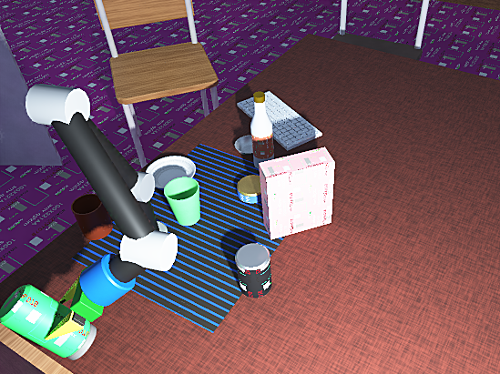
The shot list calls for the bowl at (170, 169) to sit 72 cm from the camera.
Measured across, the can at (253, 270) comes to 7 cm.
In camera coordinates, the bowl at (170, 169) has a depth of 138 cm.
